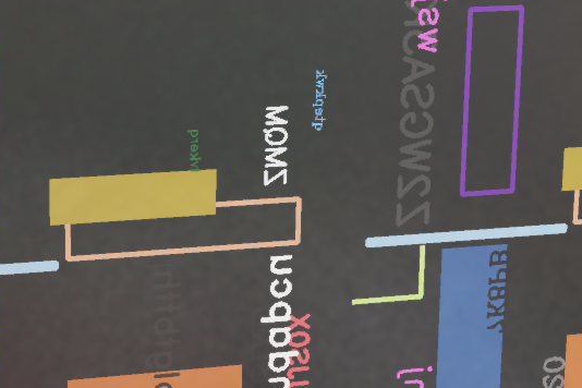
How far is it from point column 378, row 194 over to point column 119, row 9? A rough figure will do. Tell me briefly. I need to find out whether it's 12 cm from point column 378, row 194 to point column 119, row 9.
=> approx 10 cm
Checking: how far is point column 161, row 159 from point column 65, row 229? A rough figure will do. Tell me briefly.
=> 4 cm
